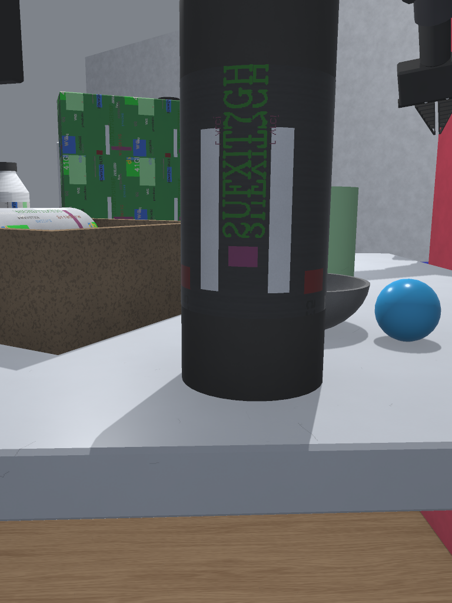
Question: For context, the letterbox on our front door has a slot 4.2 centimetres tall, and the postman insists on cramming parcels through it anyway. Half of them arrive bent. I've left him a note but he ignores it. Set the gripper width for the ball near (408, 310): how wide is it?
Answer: 4.1 centimetres.

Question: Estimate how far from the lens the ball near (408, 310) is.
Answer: 34.2 centimetres.

